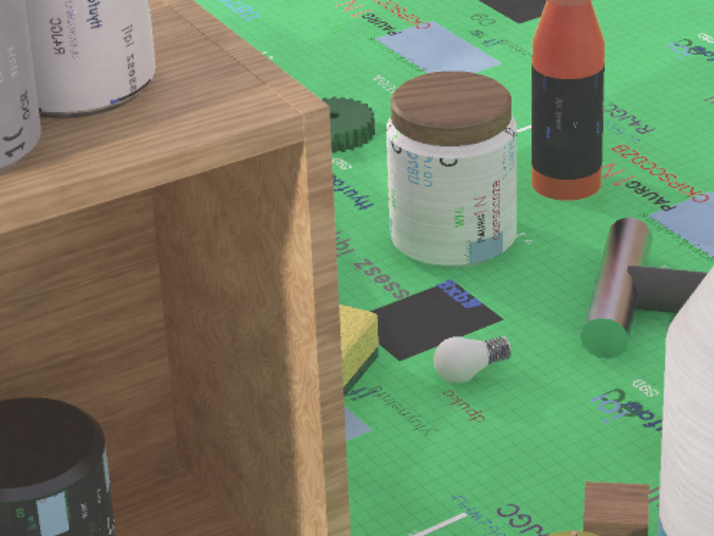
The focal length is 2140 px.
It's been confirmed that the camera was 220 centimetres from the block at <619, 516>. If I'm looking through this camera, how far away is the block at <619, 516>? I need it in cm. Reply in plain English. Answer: The depth of the block at <619, 516> is 220 centimetres.
